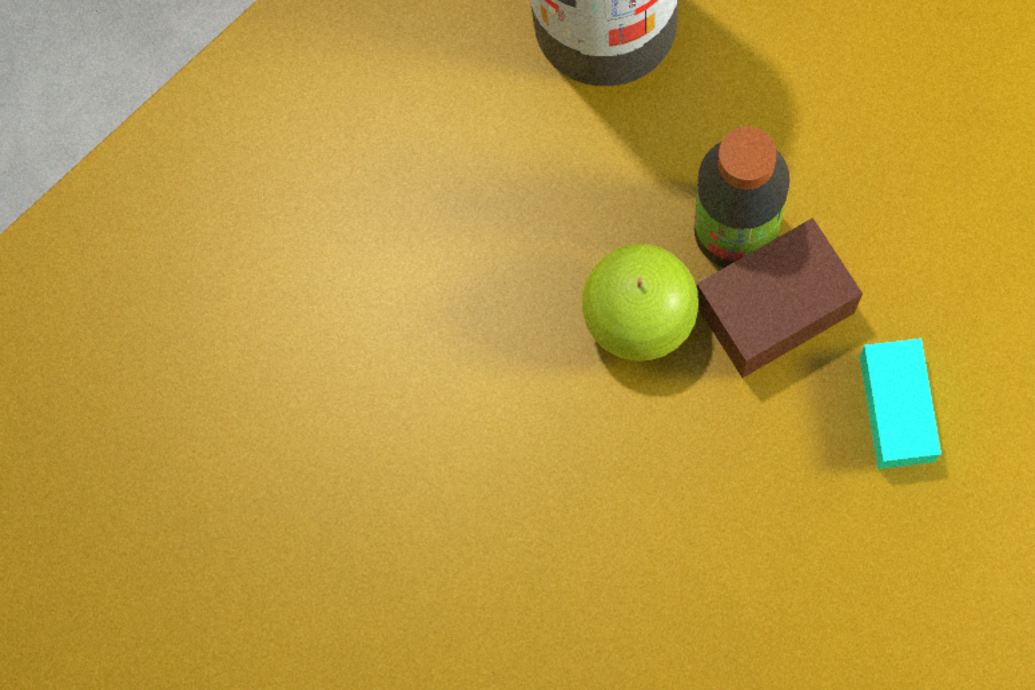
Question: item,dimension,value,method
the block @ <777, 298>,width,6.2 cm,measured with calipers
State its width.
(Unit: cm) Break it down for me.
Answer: Physical size = 6.2 cm (as stated)
There's nothing to calculate: the width is 6.2 cm.
